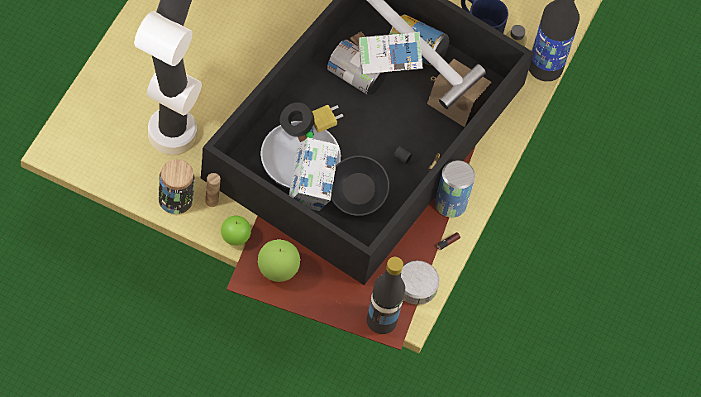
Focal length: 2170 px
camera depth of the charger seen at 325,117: 4.4 m.
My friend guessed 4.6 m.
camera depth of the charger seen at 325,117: 4.4 m.
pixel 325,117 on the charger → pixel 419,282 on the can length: 0.4 m.
